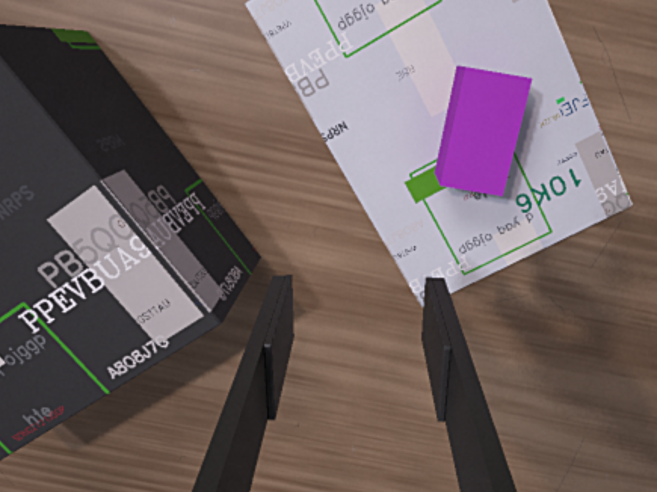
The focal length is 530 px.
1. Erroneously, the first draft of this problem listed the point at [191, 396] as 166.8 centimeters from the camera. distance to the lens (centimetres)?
35.1
